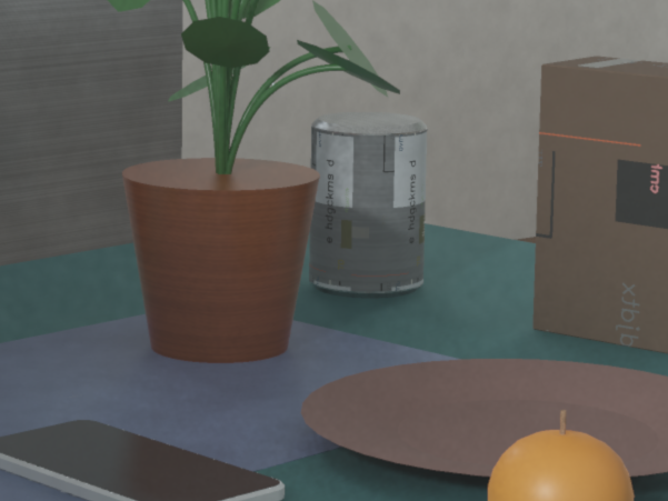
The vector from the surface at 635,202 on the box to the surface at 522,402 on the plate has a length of 18.3 cm.
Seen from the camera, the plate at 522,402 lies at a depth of 124.7 cm.
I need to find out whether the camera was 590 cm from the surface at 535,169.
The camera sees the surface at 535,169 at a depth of 603 cm.
